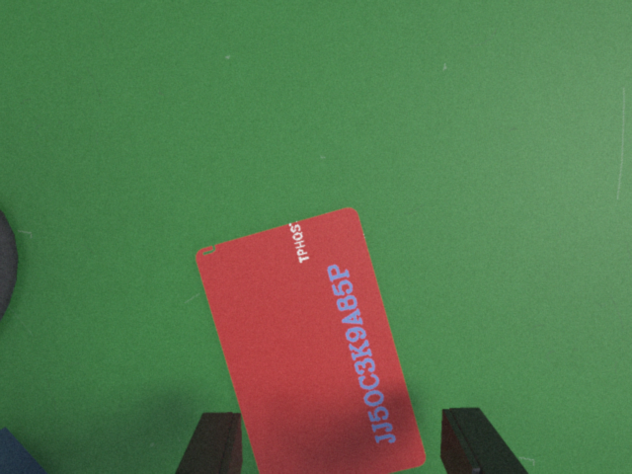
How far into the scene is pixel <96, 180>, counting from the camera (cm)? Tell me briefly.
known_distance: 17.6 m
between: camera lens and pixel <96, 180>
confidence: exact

17.6 m can't be right. It looks like about 17.6 cm.

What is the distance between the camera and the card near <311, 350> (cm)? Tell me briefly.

It's 17.4 cm away.

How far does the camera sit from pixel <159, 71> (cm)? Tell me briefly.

Approximately 17.2 cm.

